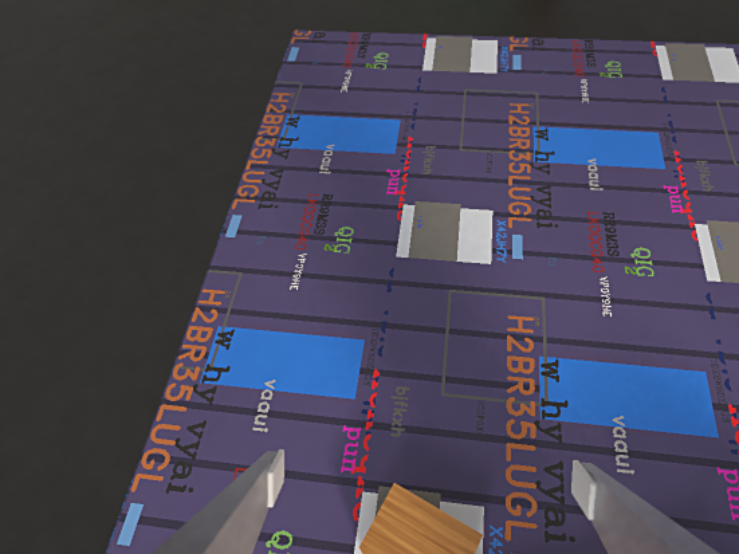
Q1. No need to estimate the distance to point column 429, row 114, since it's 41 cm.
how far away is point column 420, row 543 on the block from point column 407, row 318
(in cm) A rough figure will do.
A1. 12

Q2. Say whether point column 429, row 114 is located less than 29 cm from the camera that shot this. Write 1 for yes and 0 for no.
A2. 0

